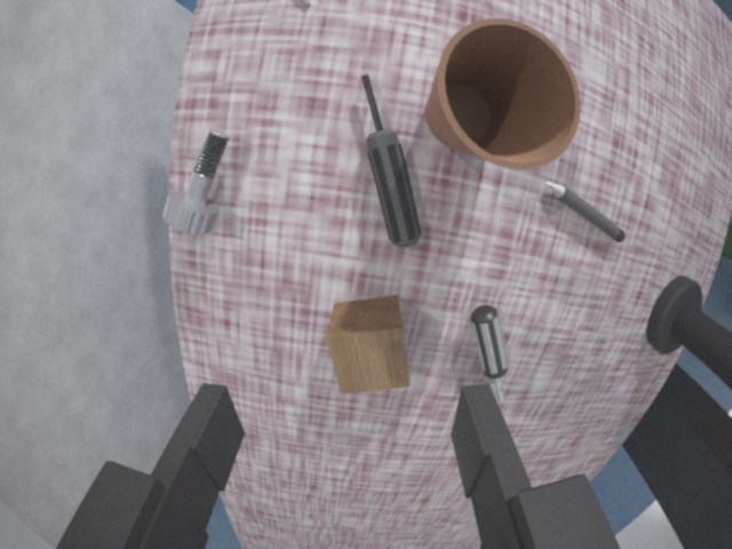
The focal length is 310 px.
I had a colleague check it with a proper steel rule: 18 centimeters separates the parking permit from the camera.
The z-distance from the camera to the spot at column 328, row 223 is 21 centimeters.
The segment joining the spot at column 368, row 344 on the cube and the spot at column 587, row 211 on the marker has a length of 18.5 centimeters.
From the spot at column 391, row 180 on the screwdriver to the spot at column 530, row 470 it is 39.5 centimeters.
